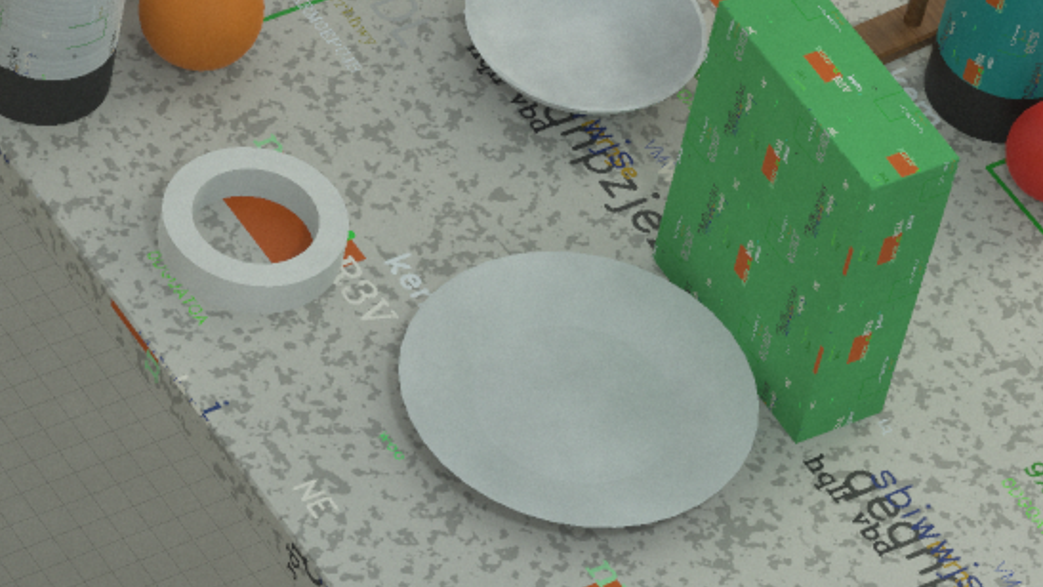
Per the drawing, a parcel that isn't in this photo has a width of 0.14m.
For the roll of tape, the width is 0.11m.
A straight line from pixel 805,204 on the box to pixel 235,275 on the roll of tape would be 0.34m long.
